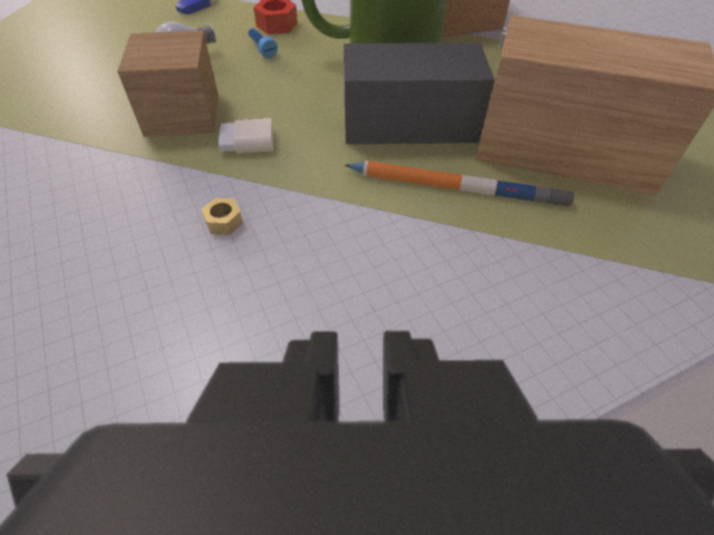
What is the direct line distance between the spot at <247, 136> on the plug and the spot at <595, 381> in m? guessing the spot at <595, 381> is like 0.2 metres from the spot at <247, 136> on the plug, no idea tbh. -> 0.243 metres
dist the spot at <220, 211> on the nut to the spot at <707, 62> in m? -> 0.279 metres
